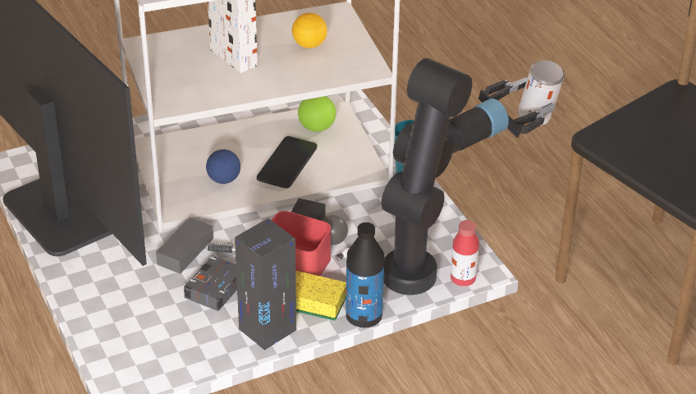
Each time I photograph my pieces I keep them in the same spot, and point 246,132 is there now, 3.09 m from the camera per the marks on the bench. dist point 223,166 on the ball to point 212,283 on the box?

about 0.29 m

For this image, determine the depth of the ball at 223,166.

about 2.92 m

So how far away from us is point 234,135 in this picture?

about 3.08 m

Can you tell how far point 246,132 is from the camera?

3.09 m

